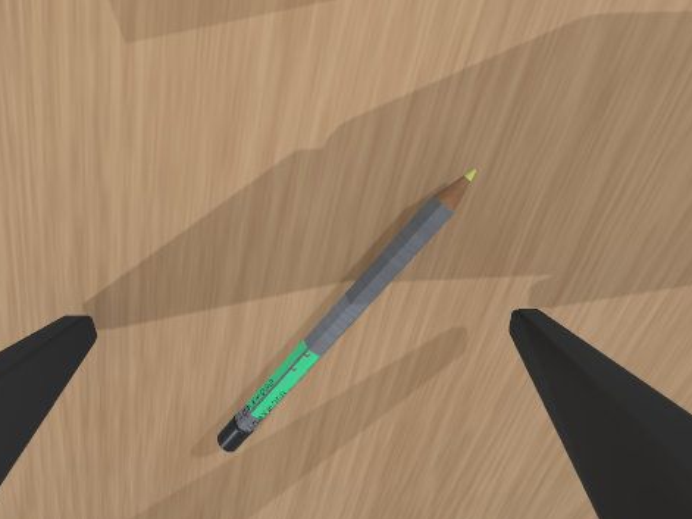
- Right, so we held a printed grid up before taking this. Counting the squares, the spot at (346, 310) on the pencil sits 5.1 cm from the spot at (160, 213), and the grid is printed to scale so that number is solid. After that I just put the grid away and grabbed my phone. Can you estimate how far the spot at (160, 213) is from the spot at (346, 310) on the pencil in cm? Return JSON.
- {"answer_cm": 5.1}
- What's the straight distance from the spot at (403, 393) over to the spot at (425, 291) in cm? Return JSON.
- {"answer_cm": 3.6}
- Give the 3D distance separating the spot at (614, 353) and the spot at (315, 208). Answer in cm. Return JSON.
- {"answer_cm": 10.1}
